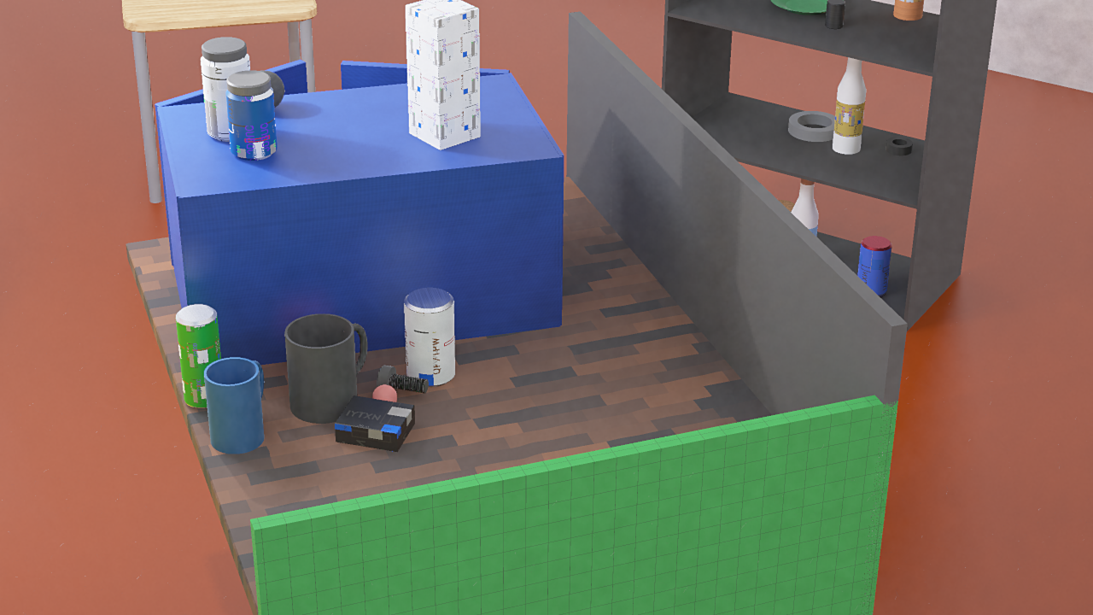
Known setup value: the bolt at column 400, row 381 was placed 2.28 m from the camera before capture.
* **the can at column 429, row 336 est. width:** 0.06 m
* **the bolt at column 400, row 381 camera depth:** 2.28 m
